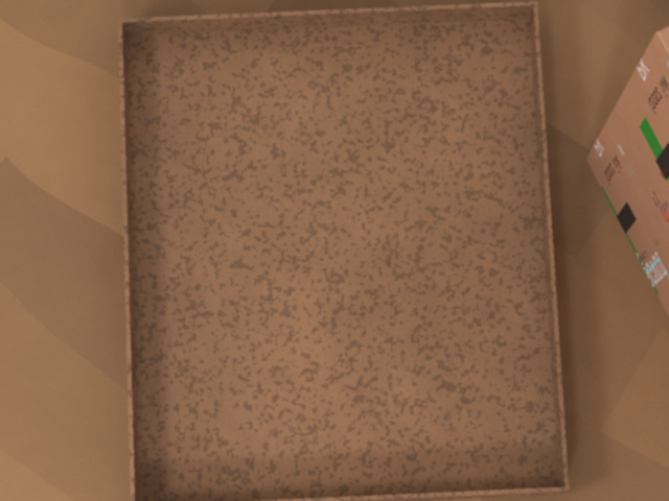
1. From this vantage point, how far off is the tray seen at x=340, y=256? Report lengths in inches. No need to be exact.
The camera is separated from the tray seen at x=340, y=256 by 41 inches.
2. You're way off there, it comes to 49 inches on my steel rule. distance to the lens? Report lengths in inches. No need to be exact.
The tray seen at x=340, y=256 sits 49 inches from the camera.
